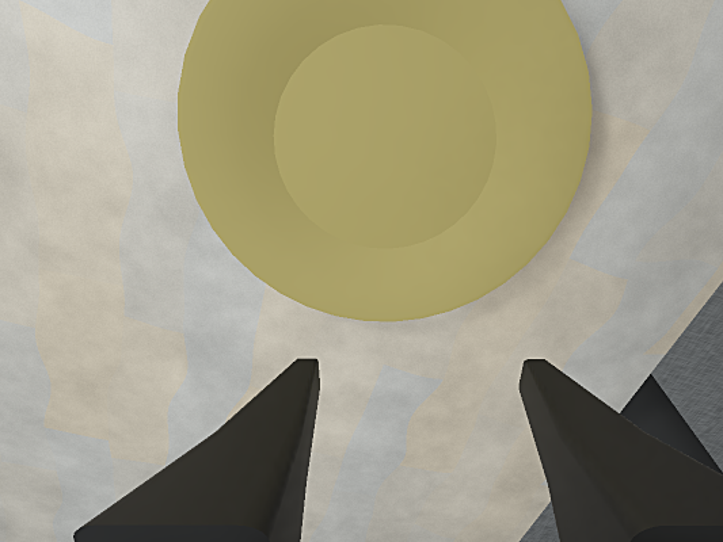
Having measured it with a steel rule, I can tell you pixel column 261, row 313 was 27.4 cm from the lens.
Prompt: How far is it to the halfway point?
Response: 13.7 cm

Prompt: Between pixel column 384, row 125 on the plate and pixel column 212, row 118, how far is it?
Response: ~7.5 cm

